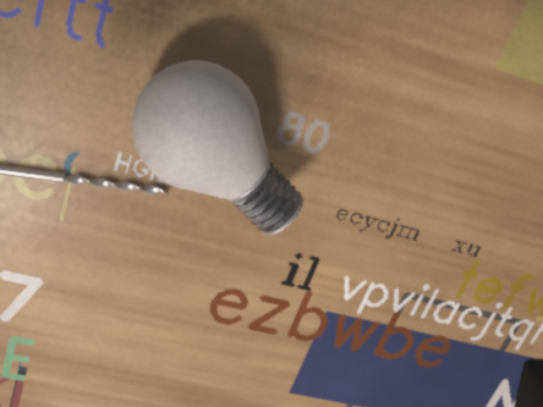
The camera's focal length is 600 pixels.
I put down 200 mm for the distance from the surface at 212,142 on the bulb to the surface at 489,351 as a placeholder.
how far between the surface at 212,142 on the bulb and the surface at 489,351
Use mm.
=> 154 mm
